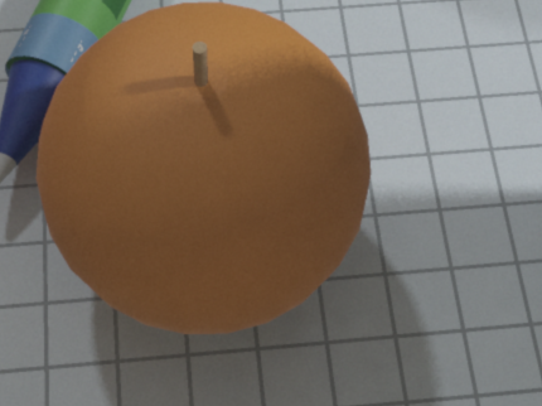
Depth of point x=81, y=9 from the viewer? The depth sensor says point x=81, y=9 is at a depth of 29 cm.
29 cm

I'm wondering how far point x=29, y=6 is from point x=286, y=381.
11.4 cm

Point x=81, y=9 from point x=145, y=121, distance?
7.2 cm

